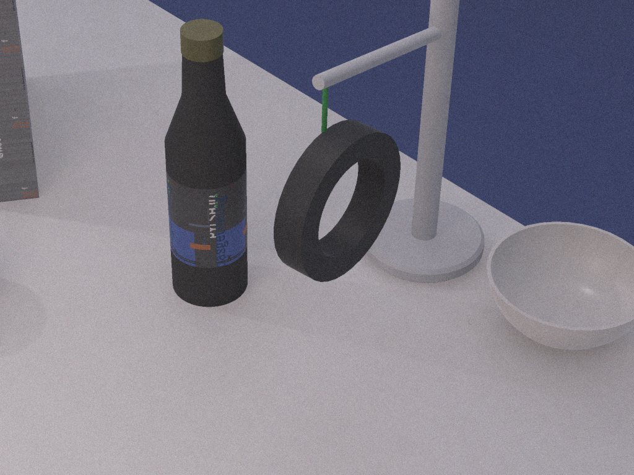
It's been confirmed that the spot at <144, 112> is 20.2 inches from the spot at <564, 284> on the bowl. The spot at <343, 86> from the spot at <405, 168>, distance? 72.3 inches
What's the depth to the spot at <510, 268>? 50.2 inches
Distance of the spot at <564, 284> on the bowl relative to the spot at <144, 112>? 20.2 inches
